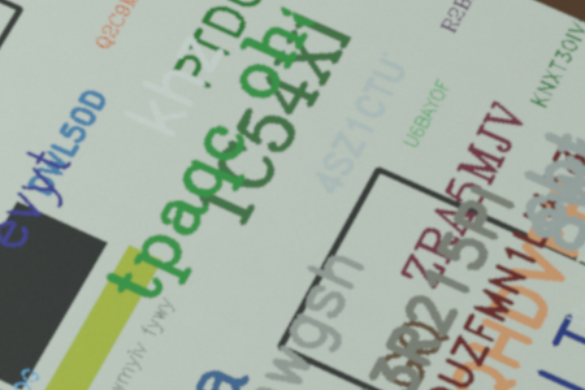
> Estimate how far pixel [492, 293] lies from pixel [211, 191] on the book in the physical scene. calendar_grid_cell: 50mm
74mm.
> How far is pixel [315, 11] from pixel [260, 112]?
34mm.
